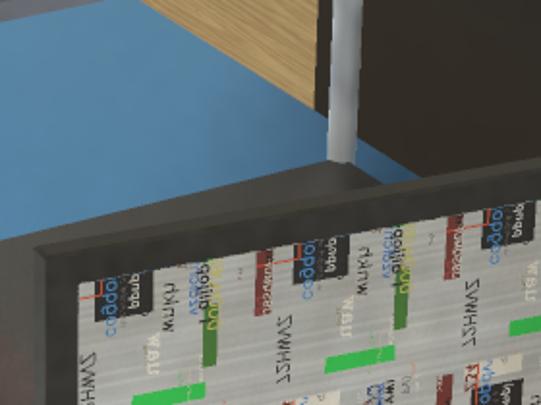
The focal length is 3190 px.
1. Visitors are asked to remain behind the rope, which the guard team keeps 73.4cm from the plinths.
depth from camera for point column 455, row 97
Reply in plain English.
Measured from the camera, point column 455, row 97 is 218.1cm away.
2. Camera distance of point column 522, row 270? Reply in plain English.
The camera is separated from point column 522, row 270 by 86.6cm.
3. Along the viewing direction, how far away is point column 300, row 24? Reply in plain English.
In camera coordinates, point column 300, row 24 has a depth of 438.9cm.
